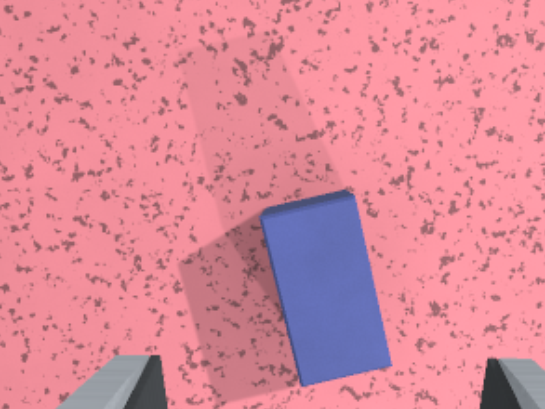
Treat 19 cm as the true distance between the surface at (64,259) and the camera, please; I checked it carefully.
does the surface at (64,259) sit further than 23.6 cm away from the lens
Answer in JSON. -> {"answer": false}
